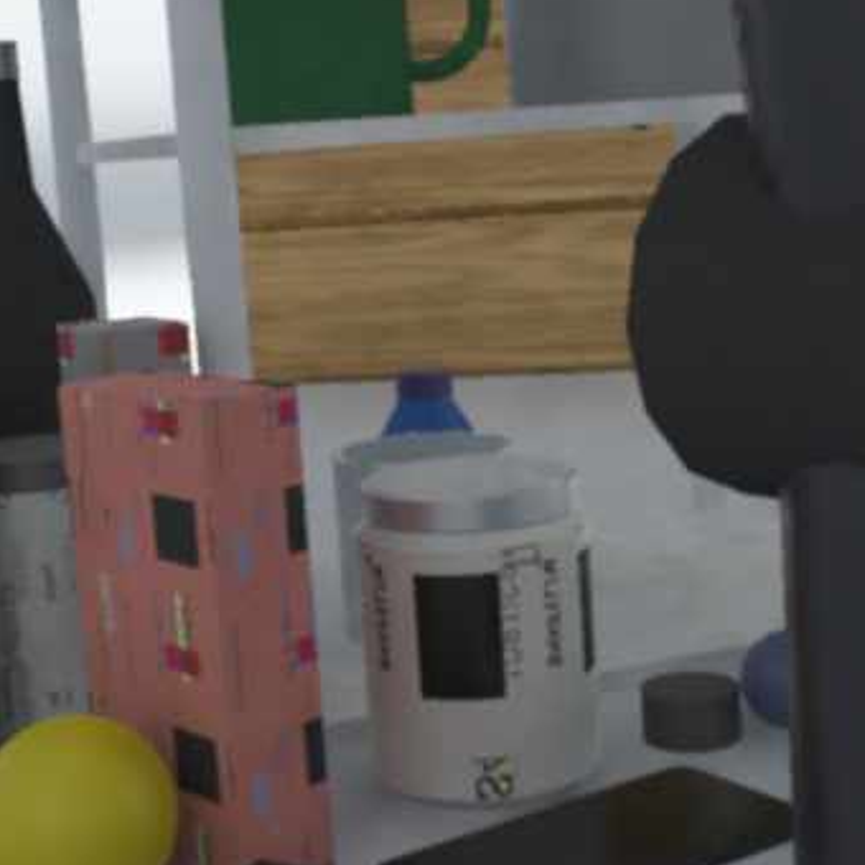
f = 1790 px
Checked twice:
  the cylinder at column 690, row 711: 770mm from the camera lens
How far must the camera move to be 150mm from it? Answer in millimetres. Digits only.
620
